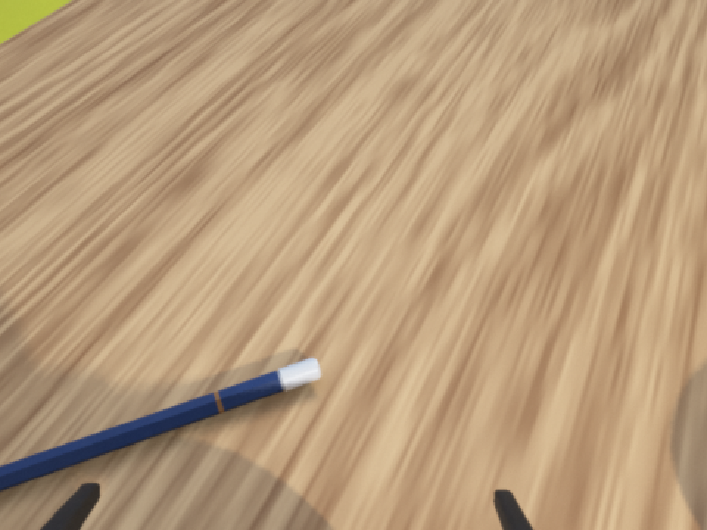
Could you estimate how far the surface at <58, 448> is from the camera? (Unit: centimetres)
about 24.2 cm
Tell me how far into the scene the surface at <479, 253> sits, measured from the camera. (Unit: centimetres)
about 30.2 cm
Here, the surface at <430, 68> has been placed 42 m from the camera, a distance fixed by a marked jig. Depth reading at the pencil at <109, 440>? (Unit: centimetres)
about 24.3 cm
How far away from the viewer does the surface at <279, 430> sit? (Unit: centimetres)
about 24.7 cm
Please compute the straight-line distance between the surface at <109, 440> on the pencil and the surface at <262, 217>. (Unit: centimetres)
about 12.5 cm
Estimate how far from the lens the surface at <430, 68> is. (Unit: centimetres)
That 42 m doesn't fit this picture. I'd estimate 42.4 cm.
